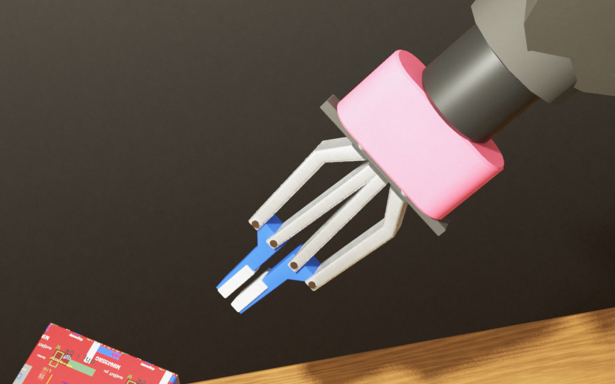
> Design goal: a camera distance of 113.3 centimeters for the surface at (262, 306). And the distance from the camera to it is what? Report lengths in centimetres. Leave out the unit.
150.8
